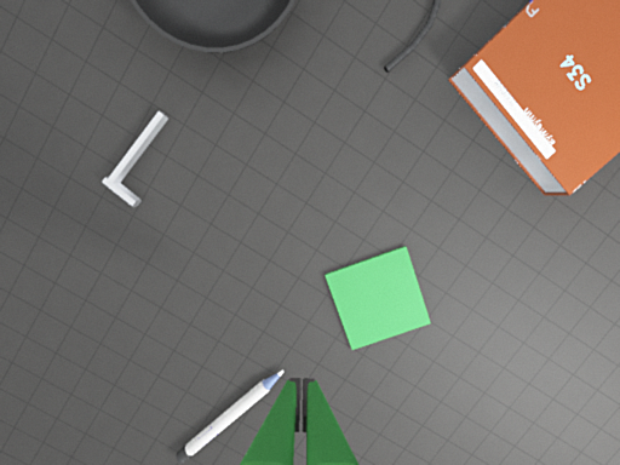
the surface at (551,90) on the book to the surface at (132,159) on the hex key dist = 0.332 m
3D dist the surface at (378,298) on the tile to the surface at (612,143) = 0.217 m
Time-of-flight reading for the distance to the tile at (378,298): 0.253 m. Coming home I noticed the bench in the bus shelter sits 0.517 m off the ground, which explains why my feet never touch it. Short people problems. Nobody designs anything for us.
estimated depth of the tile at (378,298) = 0.253 m
